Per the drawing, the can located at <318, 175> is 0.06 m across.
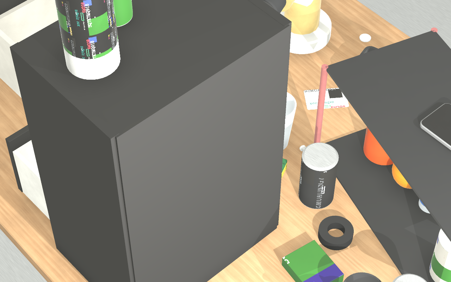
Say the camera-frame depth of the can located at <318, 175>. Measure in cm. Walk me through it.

True size ≈ 6.0 cm (as stated)
Edge pixels: (300, 173), (335, 178)
Size in the image = sqrt((335 - 300)^2 + (178 - 173)^2) = 35 px
Focal length ≈ 990 px
Depth = focal length * true size / size in the image = 990 * 6.0 / 35 = 169.7 cm
